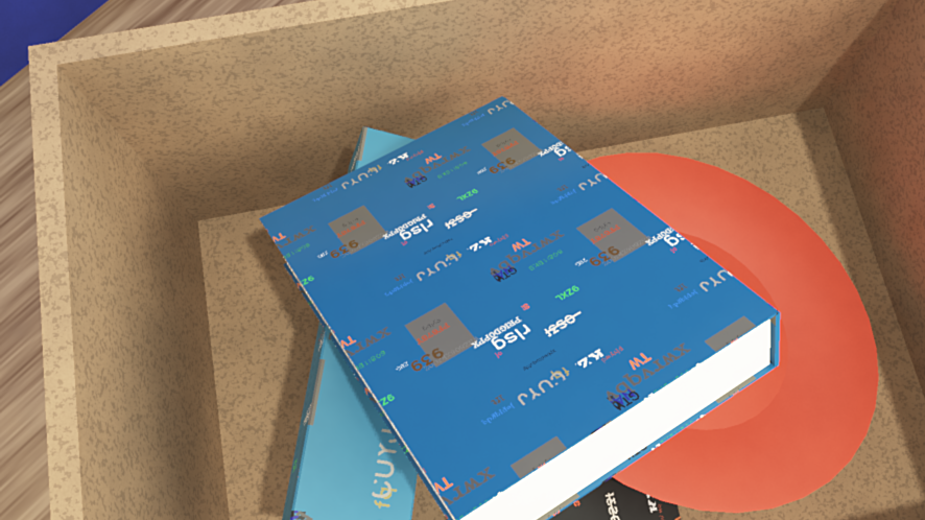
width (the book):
4.9 in
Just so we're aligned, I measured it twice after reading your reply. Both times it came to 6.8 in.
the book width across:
6.8 in
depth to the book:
16.8 in
